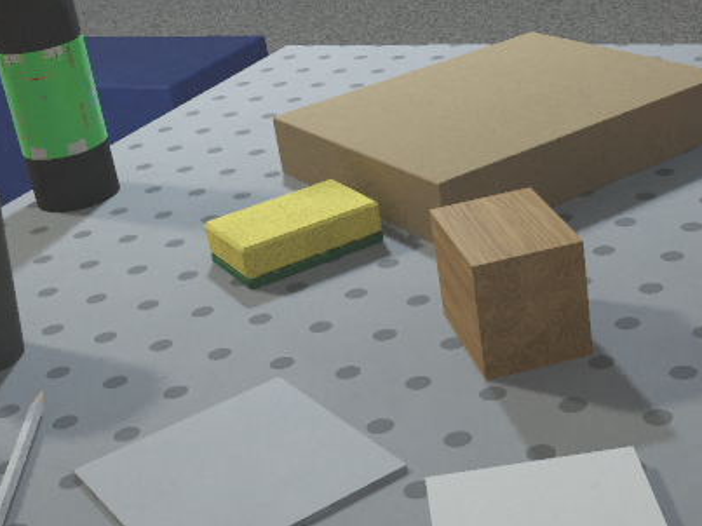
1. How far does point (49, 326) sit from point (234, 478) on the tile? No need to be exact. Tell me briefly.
Point (234, 478) on the tile and point (49, 326) are 22 cm apart.
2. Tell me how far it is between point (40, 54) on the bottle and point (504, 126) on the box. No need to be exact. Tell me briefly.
Straight-line distance, point (40, 54) on the bottle to point (504, 126) on the box: 31 cm.
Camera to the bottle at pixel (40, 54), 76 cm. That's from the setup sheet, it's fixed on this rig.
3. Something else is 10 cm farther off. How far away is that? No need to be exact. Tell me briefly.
It works out to 86 cm.
